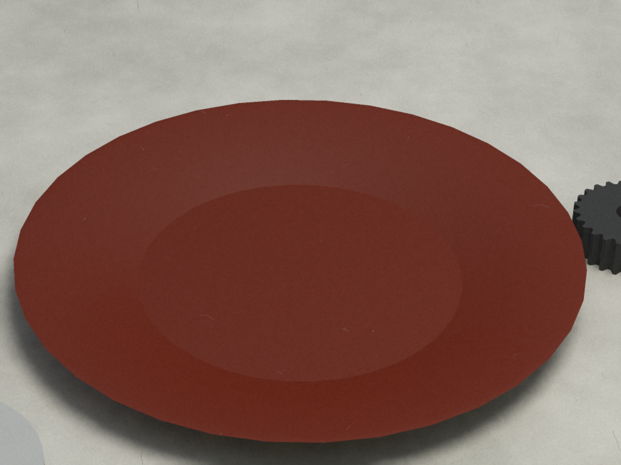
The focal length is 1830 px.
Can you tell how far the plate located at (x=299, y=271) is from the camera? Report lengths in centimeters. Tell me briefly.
The plate located at (x=299, y=271) has a depth from the camera of 78 cm.

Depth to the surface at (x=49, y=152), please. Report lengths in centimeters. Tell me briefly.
The camera is separated from the surface at (x=49, y=152) by 85.9 cm.

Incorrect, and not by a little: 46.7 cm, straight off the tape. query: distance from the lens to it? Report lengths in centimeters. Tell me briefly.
Along the camera's viewing axis, the surface at (x=49, y=152) is 46.7 cm out.

